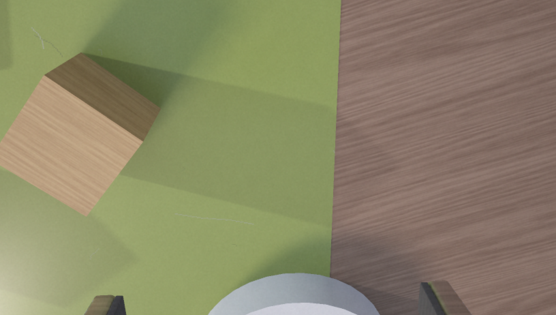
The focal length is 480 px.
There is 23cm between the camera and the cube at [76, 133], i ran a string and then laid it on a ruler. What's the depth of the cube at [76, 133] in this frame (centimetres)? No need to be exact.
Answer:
23cm
